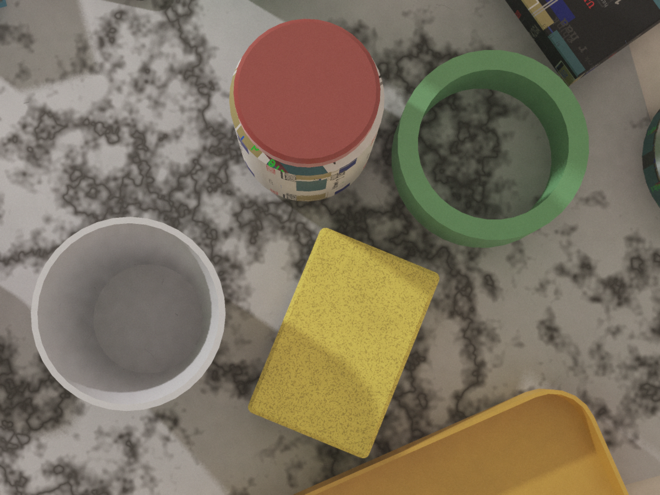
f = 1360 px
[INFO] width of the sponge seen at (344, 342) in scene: 7 cm
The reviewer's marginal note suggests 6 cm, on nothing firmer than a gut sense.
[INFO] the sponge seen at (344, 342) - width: 7 cm
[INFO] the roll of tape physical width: 10 cm
